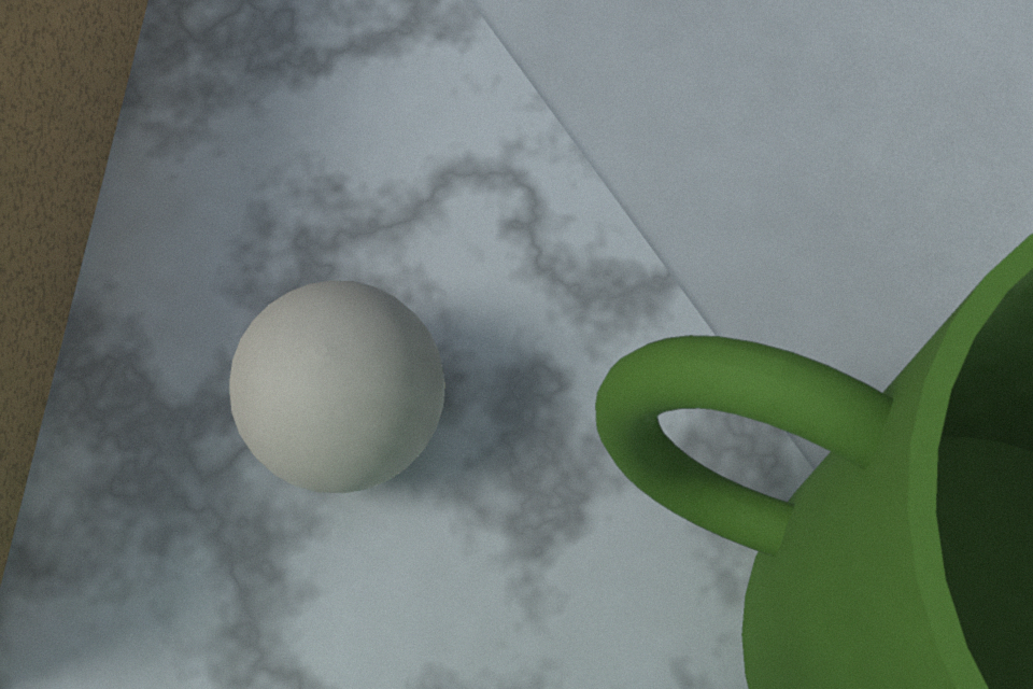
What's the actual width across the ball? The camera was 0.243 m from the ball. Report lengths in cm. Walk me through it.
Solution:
Depth ≈ 24.3 cm, as given
Endpoints: (261, 462), (412, 311)
Span in the image = √((412 - 261)² + (462 - 311)²) = 214 px
Focal length ≈ 1210 px
Actual span = depth · span in the image / focal length = 24.3 · 214 / 1210 = 4.3 cm
